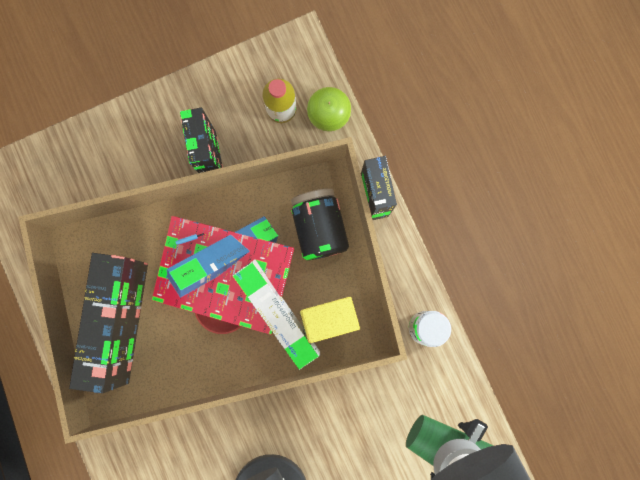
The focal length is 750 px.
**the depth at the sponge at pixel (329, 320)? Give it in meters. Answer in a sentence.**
Relative to the camera, the sponge at pixel (329, 320) sits at a depth of 1.31 m.

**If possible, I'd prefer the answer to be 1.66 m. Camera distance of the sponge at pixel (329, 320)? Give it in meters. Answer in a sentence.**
The sponge at pixel (329, 320) is at a depth of 1.31 m.

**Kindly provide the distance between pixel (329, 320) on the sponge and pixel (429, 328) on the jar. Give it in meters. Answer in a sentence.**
The straight-line distance between pixel (329, 320) on the sponge and pixel (429, 328) on the jar is 0.17 m.

